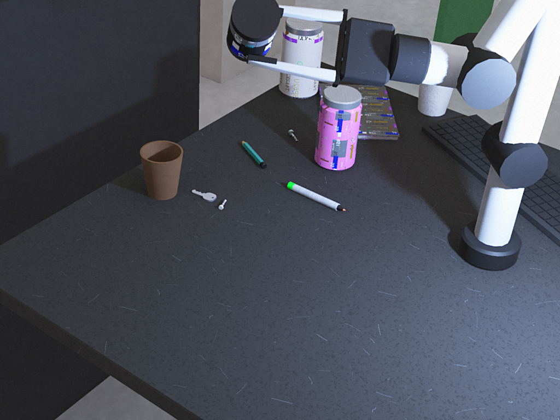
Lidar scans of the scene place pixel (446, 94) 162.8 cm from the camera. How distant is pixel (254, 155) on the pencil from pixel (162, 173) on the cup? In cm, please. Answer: 21 centimeters
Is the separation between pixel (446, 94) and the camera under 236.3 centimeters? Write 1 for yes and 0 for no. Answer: 1
